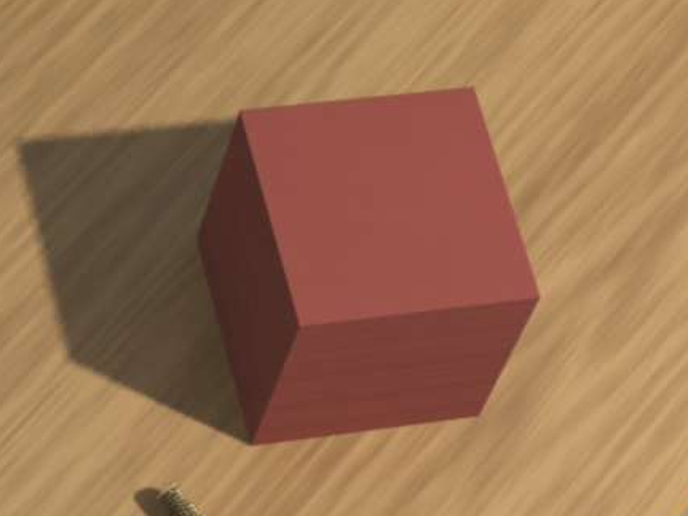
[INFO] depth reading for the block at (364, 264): 28.1 in.
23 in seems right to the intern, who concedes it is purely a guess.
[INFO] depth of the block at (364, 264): 28.1 in.
